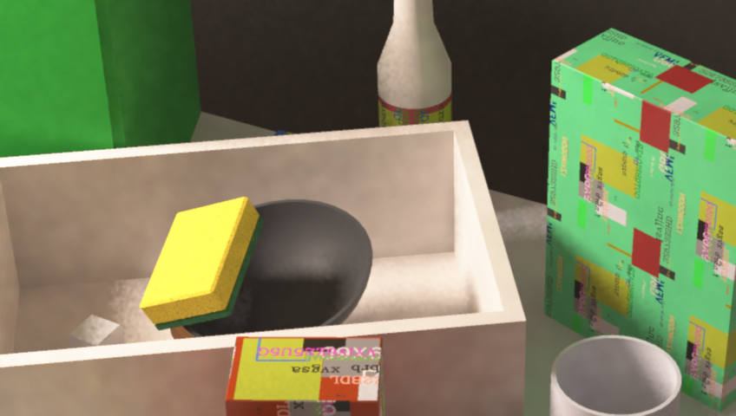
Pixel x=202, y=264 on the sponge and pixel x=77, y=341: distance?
about 13.7 cm

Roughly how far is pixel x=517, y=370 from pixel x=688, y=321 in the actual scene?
about 14.2 cm

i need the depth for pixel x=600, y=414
about 116 cm

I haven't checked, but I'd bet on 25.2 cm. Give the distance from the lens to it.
about 116 cm

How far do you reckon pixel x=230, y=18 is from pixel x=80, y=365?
about 82.1 cm

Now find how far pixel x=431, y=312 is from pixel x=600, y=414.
about 25.4 cm

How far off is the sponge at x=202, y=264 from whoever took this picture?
about 125.9 cm

